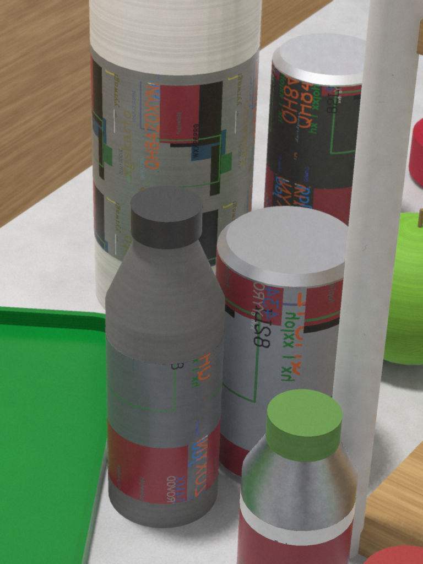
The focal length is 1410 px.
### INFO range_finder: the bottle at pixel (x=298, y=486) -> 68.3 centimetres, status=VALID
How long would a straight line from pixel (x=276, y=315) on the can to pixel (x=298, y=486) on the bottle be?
10.8 centimetres

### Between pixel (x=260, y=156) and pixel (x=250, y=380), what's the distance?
41.6 centimetres

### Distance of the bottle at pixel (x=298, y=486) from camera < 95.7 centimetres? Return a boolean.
true

